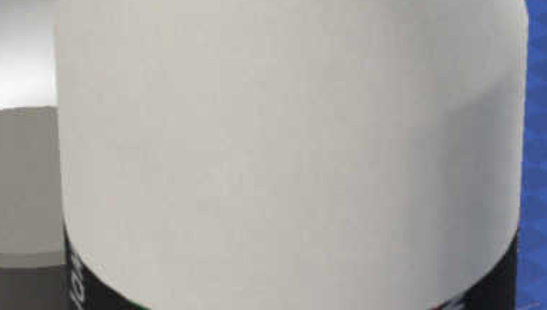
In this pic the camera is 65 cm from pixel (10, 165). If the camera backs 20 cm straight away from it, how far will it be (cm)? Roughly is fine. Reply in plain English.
That comes to 85 cm.
